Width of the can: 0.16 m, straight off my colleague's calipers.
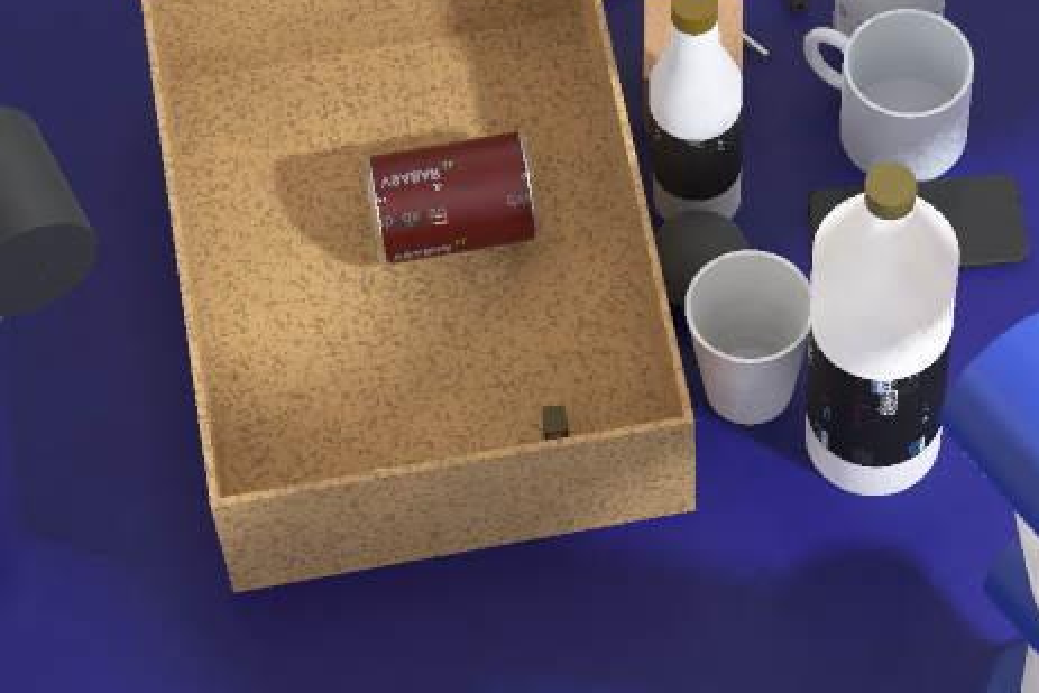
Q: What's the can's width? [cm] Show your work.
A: Real size ≈ 16.0 cm, as given
No estimate is needed, so the answer is 16.0 cm.
